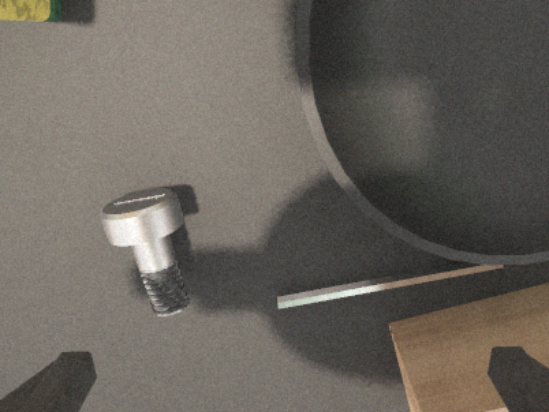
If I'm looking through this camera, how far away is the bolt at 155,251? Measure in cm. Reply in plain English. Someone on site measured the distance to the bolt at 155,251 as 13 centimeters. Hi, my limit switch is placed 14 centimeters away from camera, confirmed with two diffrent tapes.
It's 13 cm.

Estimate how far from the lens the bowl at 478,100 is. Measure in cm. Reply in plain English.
12.7 cm.

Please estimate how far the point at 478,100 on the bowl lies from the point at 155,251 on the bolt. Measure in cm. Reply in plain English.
Straight line: 9.6 cm.

